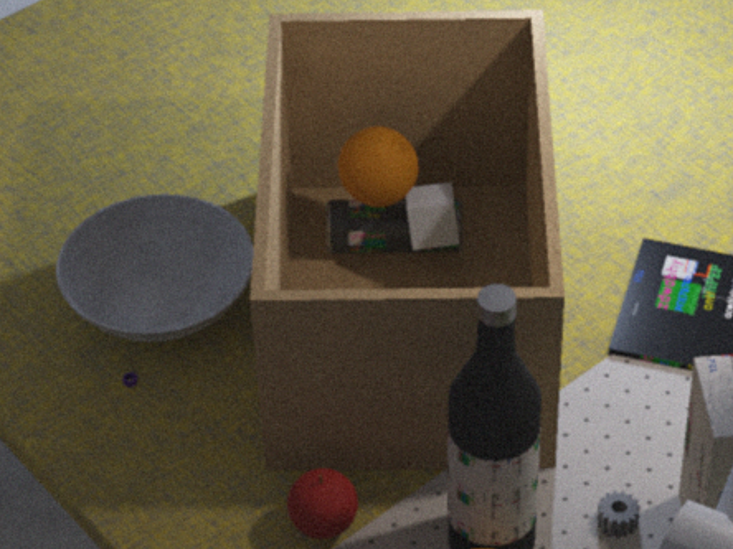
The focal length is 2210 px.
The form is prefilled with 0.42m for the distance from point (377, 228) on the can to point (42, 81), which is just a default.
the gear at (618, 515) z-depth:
1.91m
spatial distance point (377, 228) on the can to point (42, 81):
0.46m
